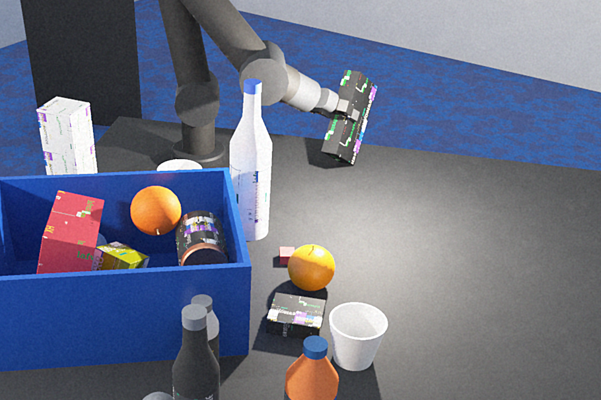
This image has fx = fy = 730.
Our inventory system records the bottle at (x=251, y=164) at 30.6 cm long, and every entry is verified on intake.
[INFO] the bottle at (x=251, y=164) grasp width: 7.4 cm
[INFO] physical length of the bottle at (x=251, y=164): 30.6 cm
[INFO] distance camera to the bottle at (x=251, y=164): 130.7 cm
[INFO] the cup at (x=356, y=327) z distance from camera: 115.3 cm
